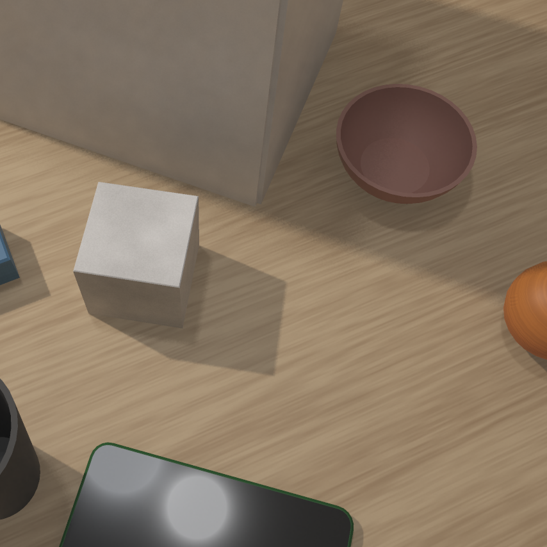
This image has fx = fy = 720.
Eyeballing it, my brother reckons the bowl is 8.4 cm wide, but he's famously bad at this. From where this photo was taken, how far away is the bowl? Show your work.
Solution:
Physical span ≈ 9.2 cm
Endpoints: (337, 143), (476, 143)
Span in the image = 476 − 337 = 139 px
Depth = focal length × physical span ÷ span in the image = 720 × 9.2 ÷ 139 = 47.7 cm
